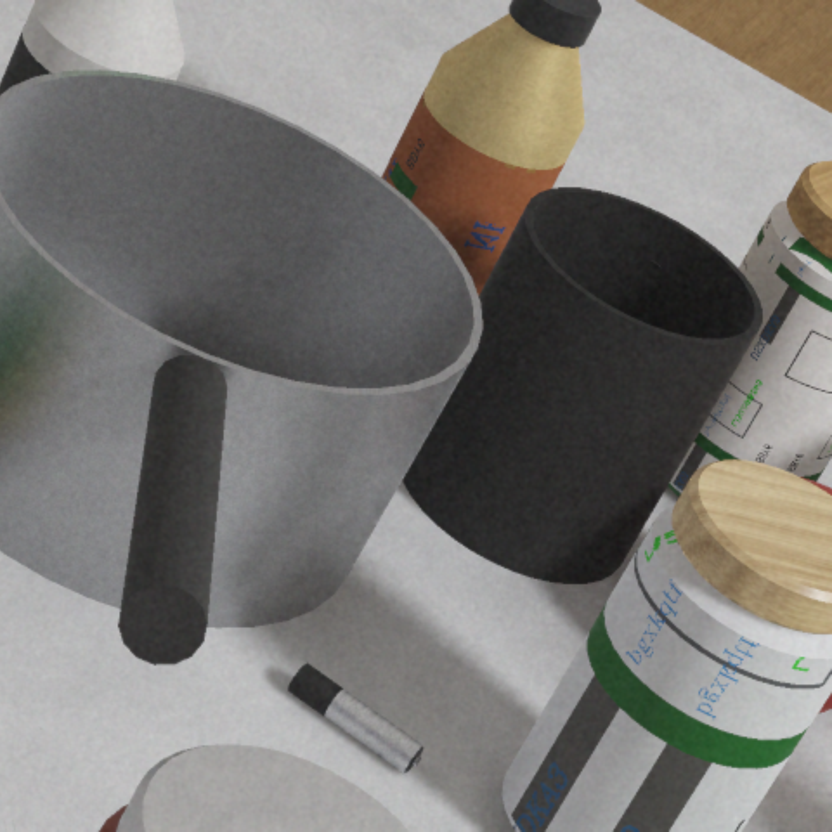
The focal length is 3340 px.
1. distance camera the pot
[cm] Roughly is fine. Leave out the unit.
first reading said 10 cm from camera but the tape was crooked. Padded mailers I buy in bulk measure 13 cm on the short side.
114
